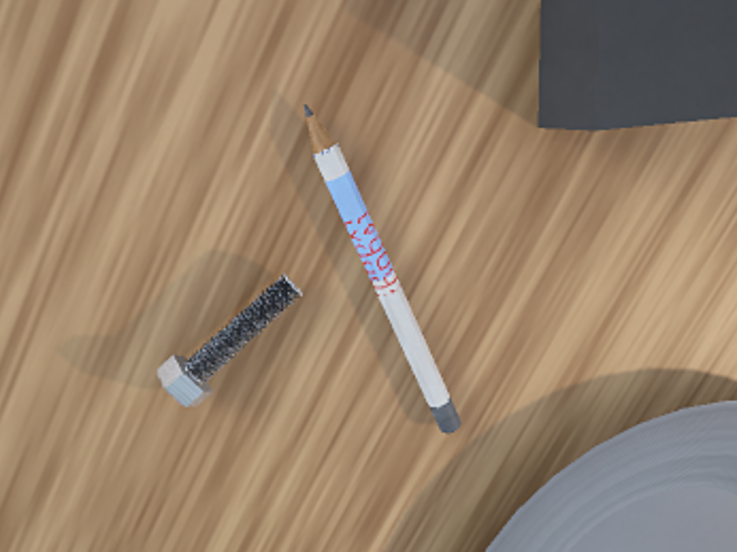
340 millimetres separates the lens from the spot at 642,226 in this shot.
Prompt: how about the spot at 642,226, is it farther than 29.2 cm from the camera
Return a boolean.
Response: True

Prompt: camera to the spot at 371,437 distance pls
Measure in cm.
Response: 33.2 cm

